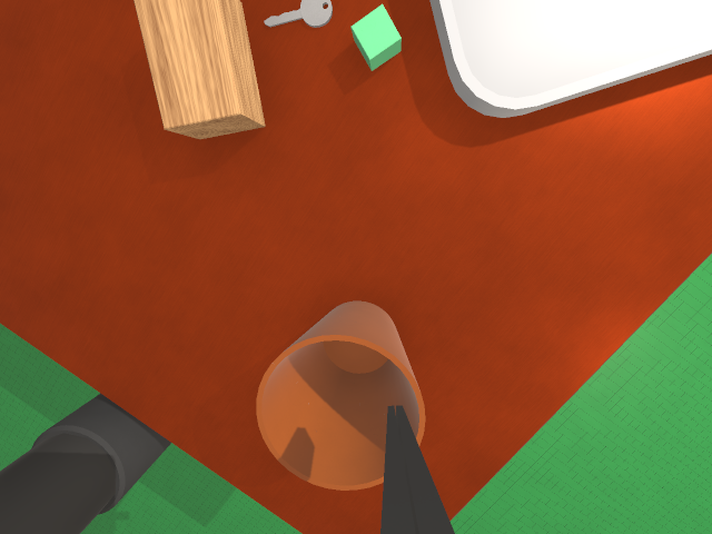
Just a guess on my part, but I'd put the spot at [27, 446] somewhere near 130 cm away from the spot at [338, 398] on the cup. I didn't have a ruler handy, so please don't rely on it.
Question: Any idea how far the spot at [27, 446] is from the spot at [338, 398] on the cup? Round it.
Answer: 160 cm.

